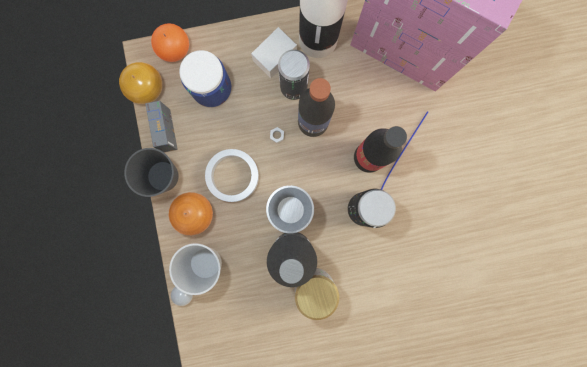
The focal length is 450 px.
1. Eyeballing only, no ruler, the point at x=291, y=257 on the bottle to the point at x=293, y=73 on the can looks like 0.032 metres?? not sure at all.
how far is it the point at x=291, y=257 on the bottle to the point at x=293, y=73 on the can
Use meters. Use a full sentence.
The distance from the point at x=291, y=257 on the bottle to the point at x=293, y=73 on the can is 0.321 metres.
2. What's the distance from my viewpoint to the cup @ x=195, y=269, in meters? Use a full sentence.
The z-distance from the camera to the cup @ x=195, y=269 is 0.85 metres.
